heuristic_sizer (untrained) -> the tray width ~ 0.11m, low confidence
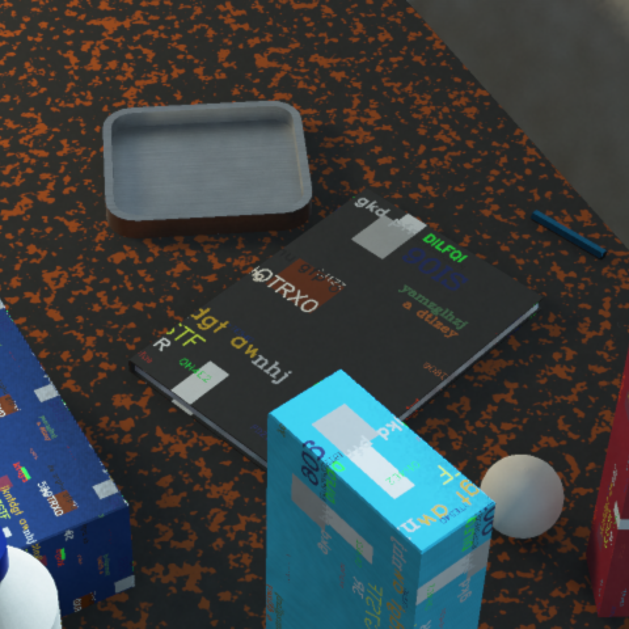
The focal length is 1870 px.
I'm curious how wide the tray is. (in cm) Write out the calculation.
Distance from the camera ≈ 107.2 cm
Endpoints: (105, 174), (306, 164)
Span in pixels = sqrt((306 - 105)^2 + (174 - 164)^2) = 201 px
Real span = distance from the camera * span in pixels / focal length = 107.2 * 201 / 1870 = 11.5 cm
